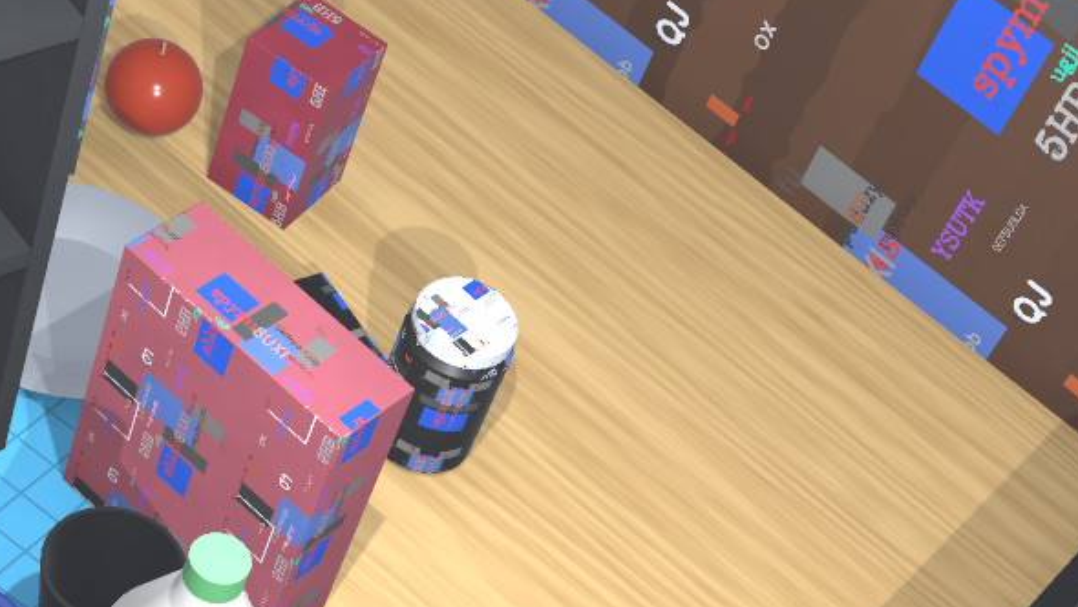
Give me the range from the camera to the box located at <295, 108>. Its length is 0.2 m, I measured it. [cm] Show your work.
Physical size = 20.0 cm (as stated)
Opposite edges: (258, 212), (330, 5)
Size in the image = √((330 − 258)² + (212 − 5)²) = 219 px
Focal length ≈ 2530 px
Depth = focal length × physical size ÷ size in the image = 2530 × 20.0 ÷ 219 = 231.1 cm
